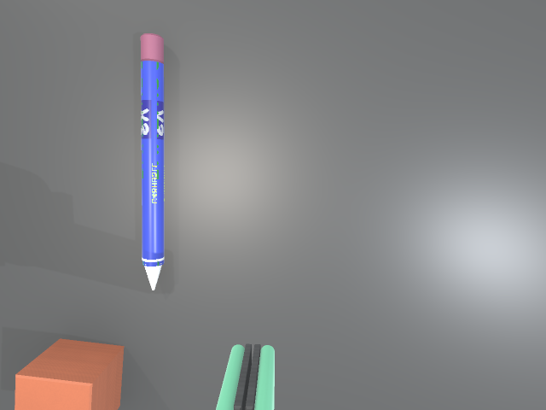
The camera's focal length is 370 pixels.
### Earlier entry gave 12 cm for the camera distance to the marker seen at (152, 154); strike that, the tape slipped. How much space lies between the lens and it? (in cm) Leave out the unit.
18.8

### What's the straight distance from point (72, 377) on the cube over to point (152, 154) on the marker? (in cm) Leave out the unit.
11.7

